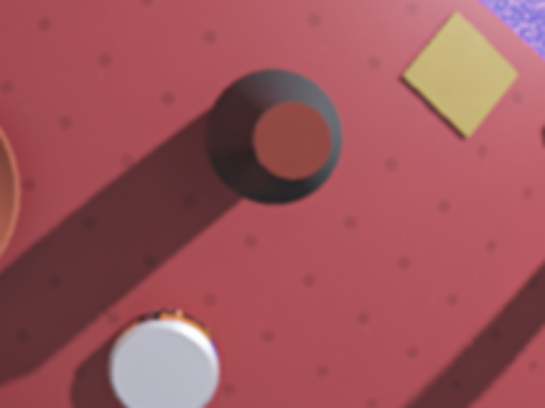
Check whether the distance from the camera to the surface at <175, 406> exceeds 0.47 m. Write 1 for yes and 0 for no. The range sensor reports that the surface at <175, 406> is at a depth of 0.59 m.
1
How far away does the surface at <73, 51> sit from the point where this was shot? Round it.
0.58 m
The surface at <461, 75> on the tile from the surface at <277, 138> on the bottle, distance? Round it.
0.38 m
